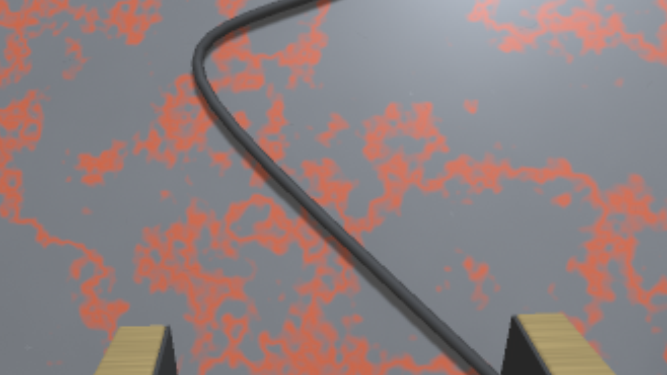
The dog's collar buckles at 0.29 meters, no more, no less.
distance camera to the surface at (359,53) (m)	0.224
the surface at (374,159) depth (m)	0.215
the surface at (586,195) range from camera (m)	0.206
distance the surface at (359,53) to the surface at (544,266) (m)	0.105
